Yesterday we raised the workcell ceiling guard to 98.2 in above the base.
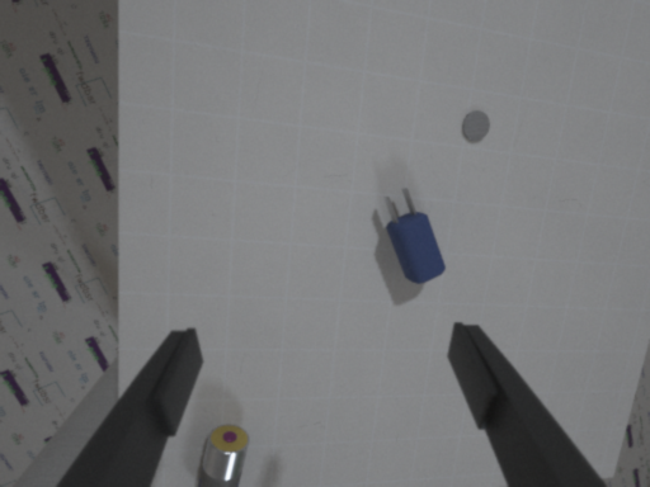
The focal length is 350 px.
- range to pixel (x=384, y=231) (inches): 9.1
